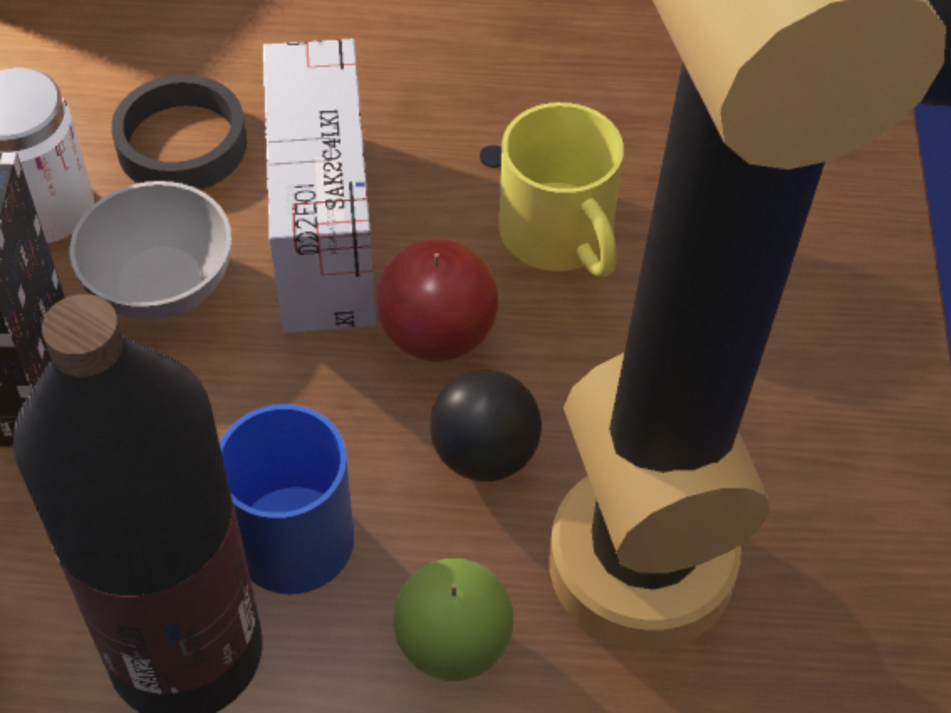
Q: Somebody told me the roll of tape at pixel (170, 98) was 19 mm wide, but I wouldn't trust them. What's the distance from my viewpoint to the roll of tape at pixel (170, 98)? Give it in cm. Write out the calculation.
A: Physical size ≈ 9.3 cm
Opposite edges: (111, 131), (245, 131)
Size in pixels = 245 − 111 = 134 px
Focal length ≈ 1550 px
Distance = focal length × physical size / size in pixels = 1550 × 9.3 / 134 = 107.6 cm
